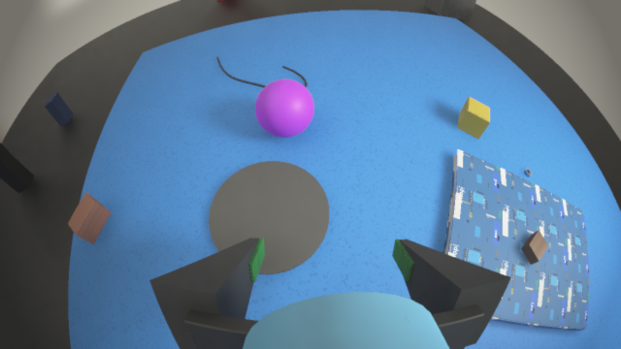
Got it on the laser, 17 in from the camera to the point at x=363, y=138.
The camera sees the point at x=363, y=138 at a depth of 17 in.
